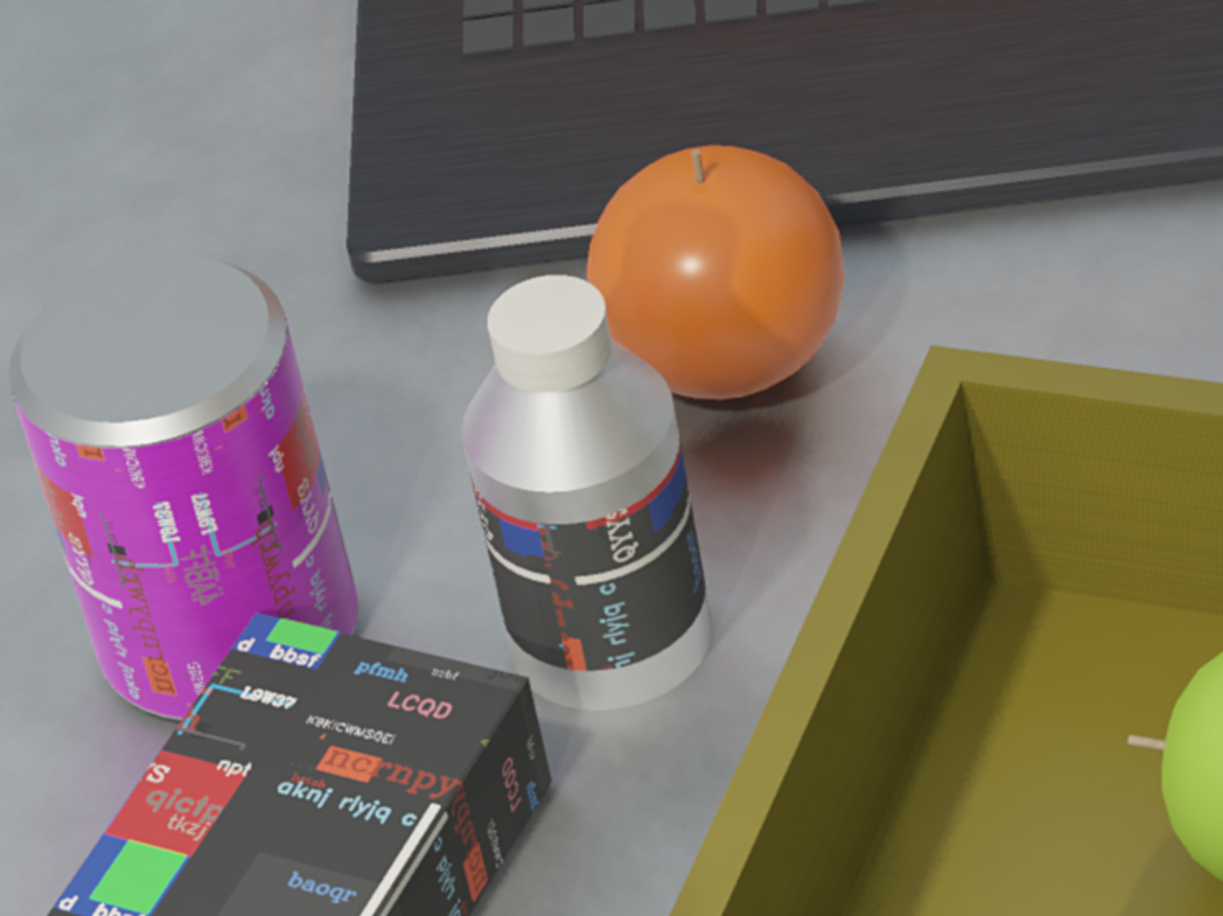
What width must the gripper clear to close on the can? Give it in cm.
7.2 centimetres
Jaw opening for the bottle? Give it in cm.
5.5 centimetres
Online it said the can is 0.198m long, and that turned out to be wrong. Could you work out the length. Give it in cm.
10.3 centimetres
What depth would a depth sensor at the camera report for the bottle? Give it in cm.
111.8 centimetres
